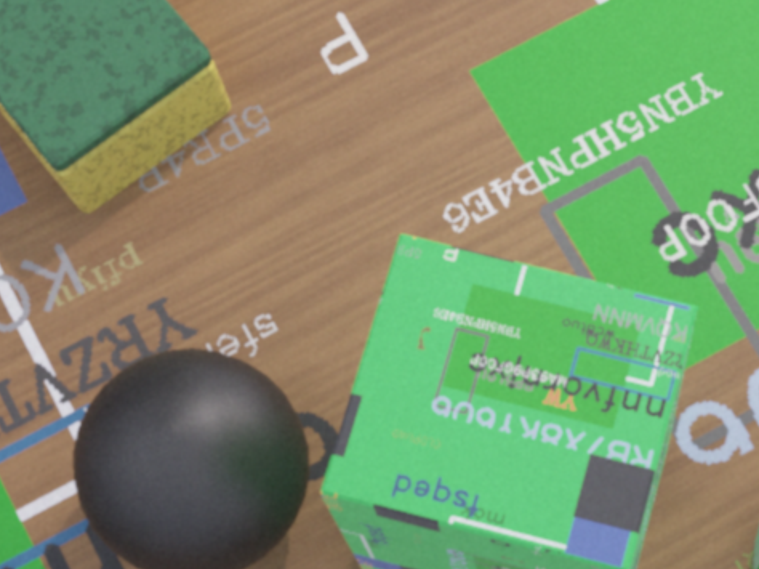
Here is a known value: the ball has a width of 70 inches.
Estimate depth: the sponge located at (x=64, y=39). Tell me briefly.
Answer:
Somewhere near 20.2 inches.
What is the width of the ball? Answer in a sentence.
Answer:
That 70 inches doesn't fit this picture. I'd estimate 2.5 inches.
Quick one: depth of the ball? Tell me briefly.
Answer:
Maybe 17.8 inches.
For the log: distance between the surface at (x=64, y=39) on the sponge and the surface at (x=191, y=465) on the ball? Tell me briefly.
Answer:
About 6.1 inches.
